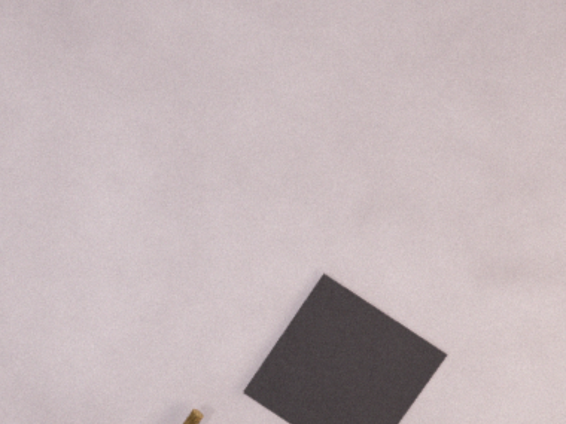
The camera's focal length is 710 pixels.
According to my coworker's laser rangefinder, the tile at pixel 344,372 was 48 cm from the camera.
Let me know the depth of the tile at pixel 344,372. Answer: The camera is 48 cm from the tile at pixel 344,372.
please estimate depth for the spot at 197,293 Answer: The camera is 47.9 cm from the spot at 197,293.
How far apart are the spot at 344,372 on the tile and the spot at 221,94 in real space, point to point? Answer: I get 20.3 cm.
